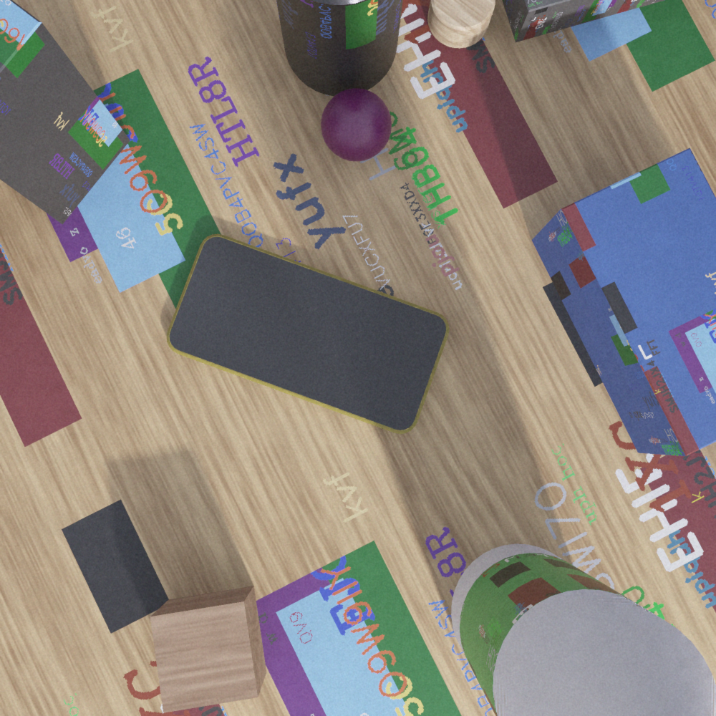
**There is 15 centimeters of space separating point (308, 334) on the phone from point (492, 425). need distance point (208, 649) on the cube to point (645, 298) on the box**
around 35.9 centimeters

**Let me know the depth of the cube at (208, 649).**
around 59.3 centimeters

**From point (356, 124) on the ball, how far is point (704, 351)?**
around 27.7 centimeters

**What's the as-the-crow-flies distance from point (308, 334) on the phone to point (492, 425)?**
15 centimeters

